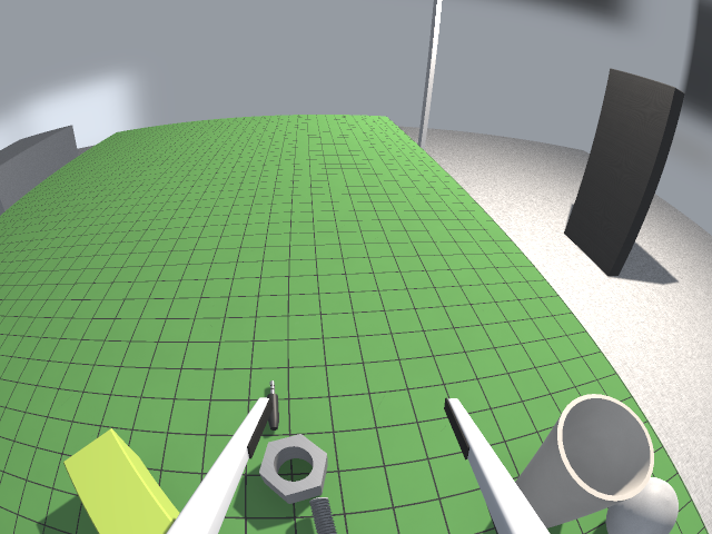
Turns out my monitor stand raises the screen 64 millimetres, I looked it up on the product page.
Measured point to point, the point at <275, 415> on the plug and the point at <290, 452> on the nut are 33 millimetres apart.
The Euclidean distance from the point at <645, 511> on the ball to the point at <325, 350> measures 276 millimetres.
